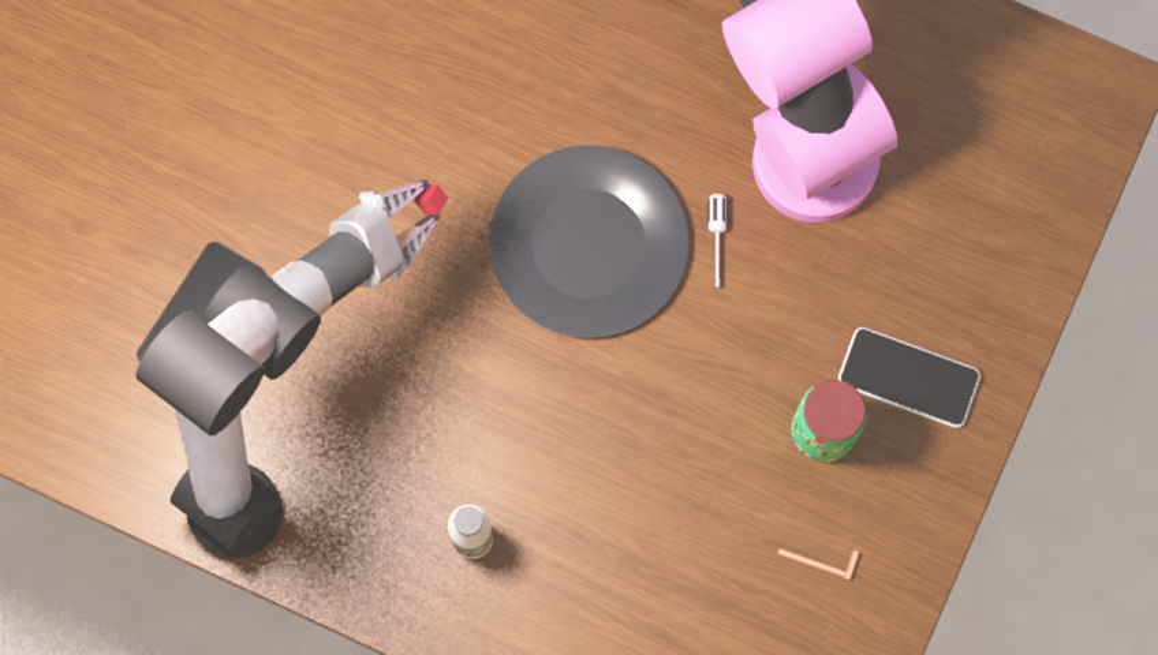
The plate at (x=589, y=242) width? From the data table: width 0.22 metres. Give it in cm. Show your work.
Physical size = 22.0 cm (from the question)
So the width is 22.0 cm.
